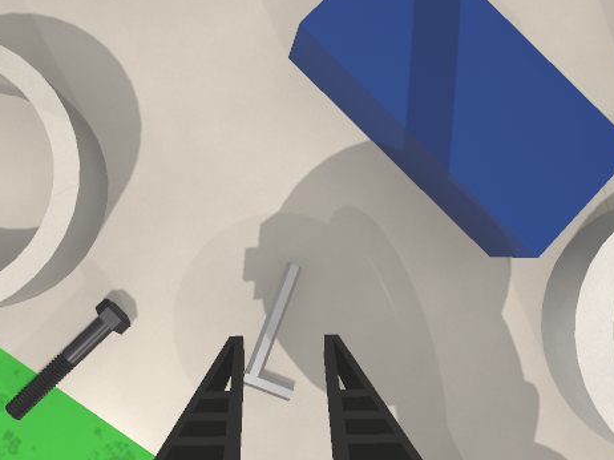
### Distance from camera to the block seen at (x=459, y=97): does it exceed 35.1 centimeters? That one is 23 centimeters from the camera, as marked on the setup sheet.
no

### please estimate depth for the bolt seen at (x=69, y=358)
approximately 23.7 centimeters

